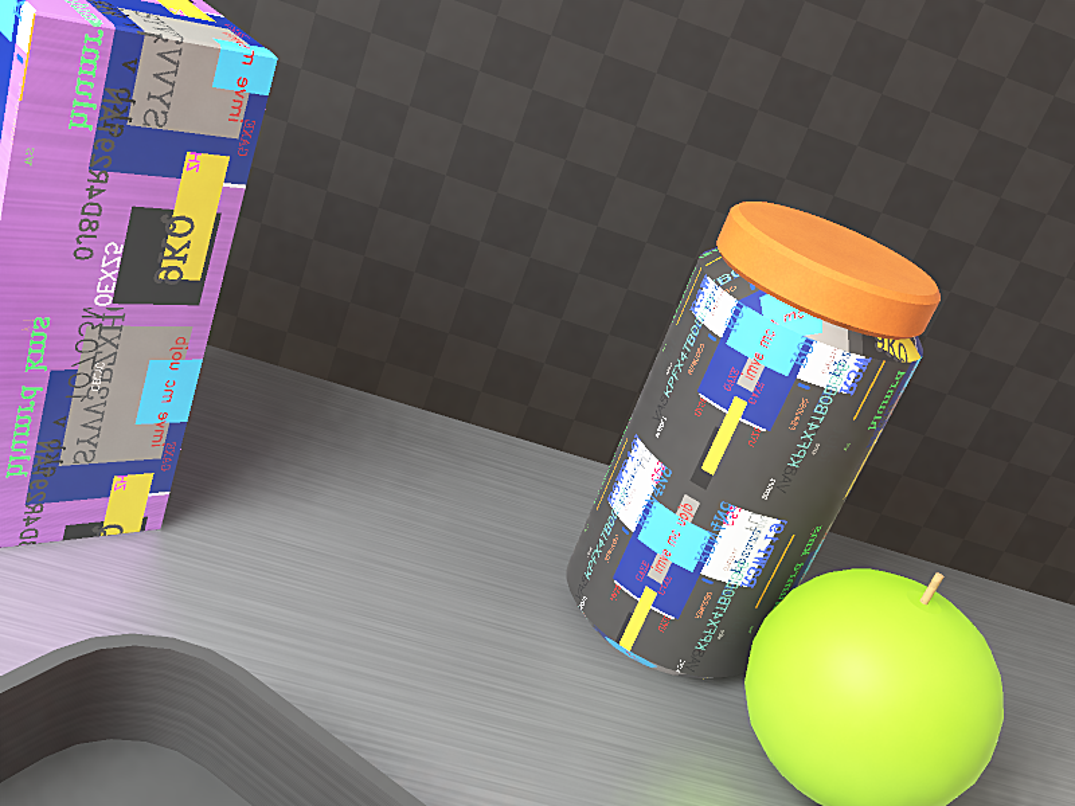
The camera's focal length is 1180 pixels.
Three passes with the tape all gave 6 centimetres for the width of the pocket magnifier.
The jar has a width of 7.4 centimetres.
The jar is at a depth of 35.8 centimetres.
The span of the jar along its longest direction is 15.9 centimetres.
